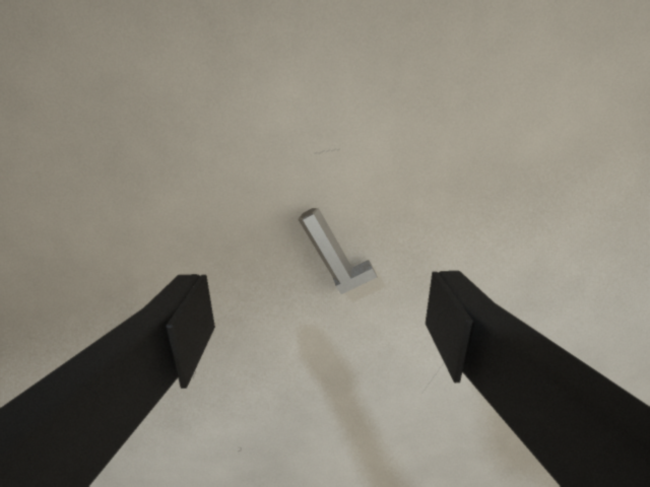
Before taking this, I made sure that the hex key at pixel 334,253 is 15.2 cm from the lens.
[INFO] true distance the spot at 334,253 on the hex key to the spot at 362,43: 8.7 cm
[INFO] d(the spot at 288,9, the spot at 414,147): 7.3 cm
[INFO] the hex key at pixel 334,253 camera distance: 15.2 cm
